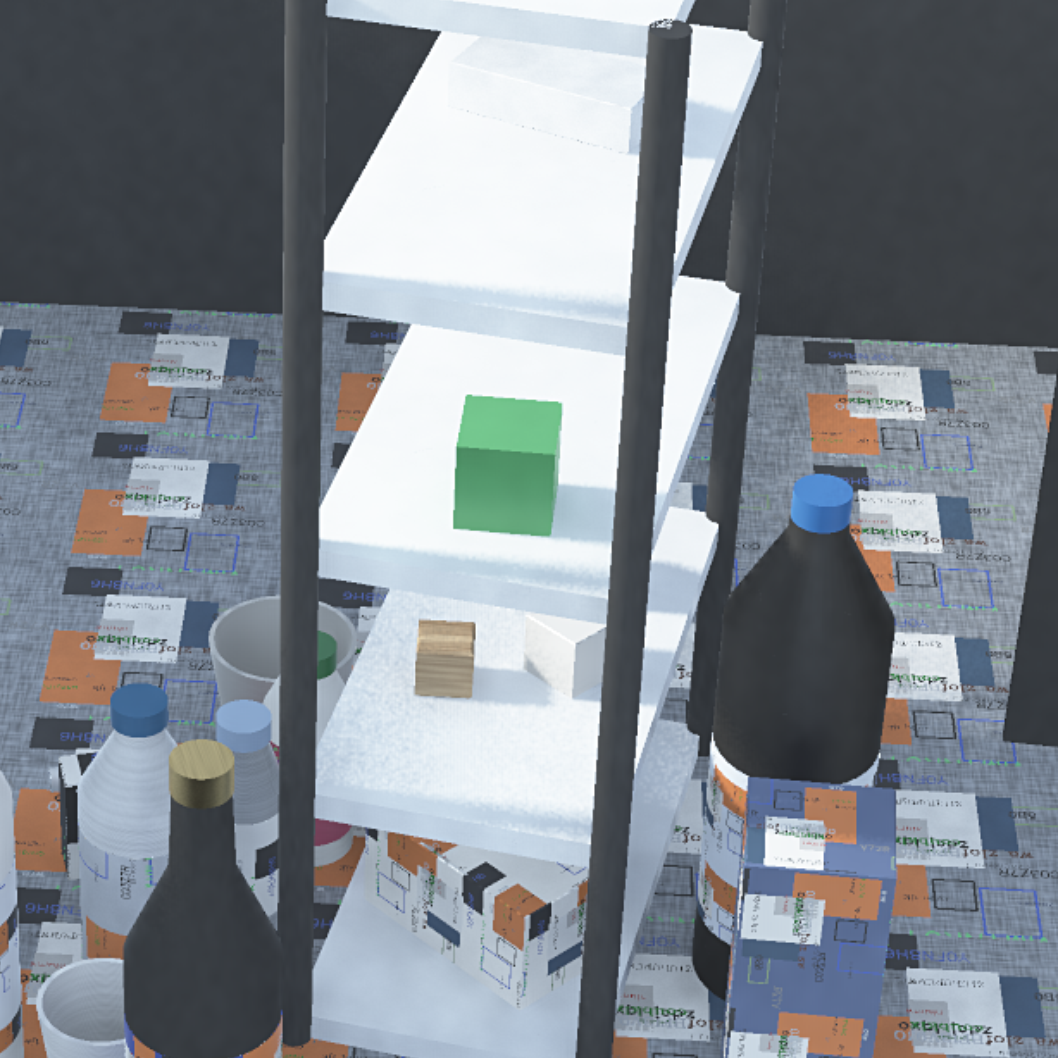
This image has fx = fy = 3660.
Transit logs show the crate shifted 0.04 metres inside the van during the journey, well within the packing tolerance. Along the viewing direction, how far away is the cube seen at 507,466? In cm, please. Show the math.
Actual size: about 4.9 cm
Opposite edges: (455, 461), (556, 469)
Size in the image = sqrt((556 - 455)^2 + (469 - 461)^2) = 101 px
Depth = focal length * actual size / size in the image = 3660 * 4.9 / 101 = 177.6 cm
